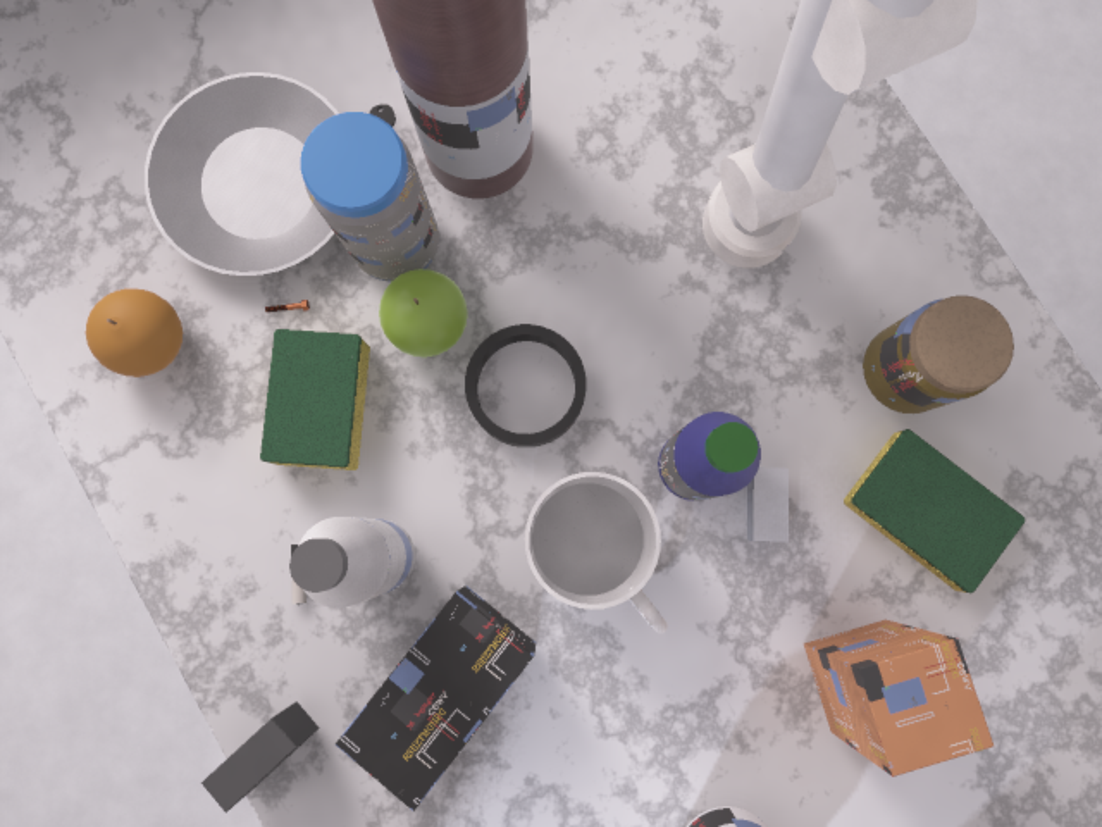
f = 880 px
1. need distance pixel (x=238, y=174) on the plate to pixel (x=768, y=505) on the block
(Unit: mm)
Estimated: 491 mm.
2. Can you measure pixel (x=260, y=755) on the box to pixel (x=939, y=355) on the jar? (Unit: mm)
Roughly 528 mm.
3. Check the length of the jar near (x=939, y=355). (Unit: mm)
around 108 mm
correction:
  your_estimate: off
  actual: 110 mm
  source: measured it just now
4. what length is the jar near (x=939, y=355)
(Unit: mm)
It's 110 mm long.
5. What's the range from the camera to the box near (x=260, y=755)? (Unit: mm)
The depth is 606 mm.
